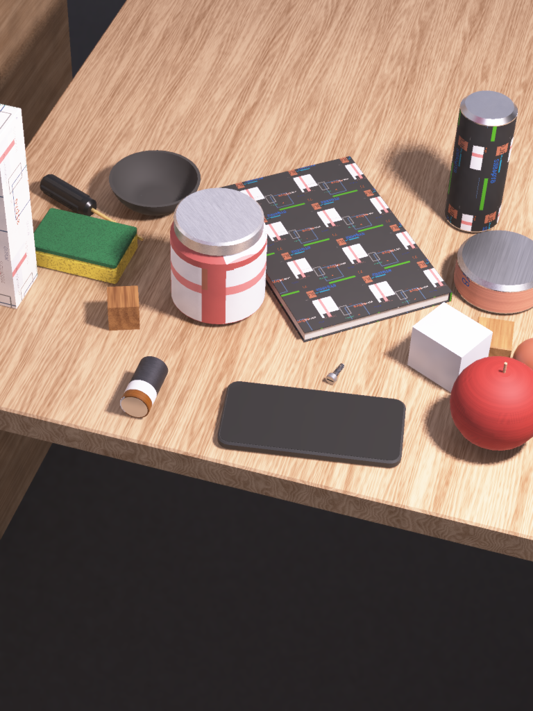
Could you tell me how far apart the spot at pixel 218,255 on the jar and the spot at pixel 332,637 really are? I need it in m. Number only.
1.08

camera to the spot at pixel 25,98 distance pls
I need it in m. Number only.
2.06

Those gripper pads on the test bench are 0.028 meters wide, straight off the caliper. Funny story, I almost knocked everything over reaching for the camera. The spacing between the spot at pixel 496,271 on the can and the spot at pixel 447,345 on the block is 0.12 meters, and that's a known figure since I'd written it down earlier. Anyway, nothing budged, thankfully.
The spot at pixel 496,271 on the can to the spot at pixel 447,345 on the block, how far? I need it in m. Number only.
0.12

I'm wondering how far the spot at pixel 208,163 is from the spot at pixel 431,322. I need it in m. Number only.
0.34

